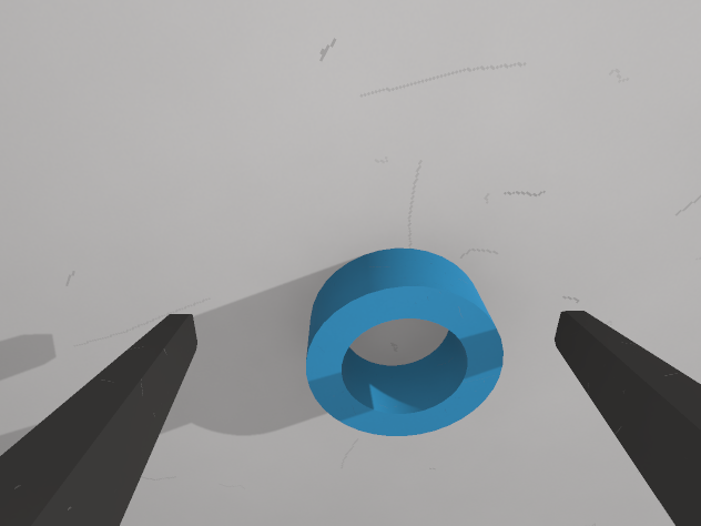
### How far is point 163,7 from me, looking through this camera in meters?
0.085

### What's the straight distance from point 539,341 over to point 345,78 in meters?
0.094

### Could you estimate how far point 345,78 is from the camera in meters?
0.092

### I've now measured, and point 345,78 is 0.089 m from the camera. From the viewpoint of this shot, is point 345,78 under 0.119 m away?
Yes.

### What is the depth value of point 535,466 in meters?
0.152

